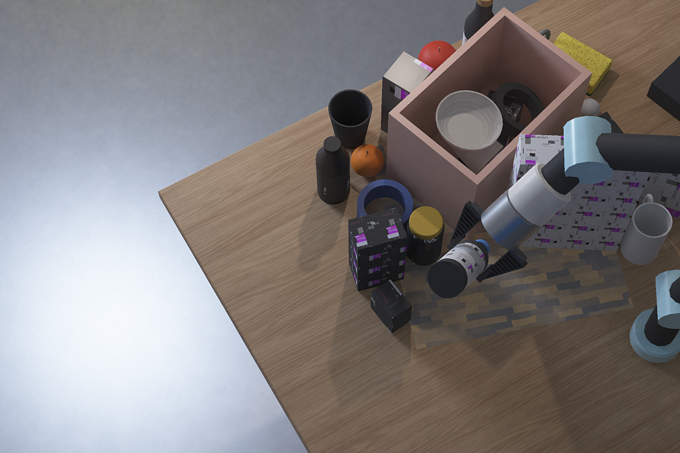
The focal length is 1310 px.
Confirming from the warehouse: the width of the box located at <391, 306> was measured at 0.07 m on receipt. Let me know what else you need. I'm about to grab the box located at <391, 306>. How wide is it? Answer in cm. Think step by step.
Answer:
True span ≈ 7.0 cm (given)
Answer: 7.0 cm
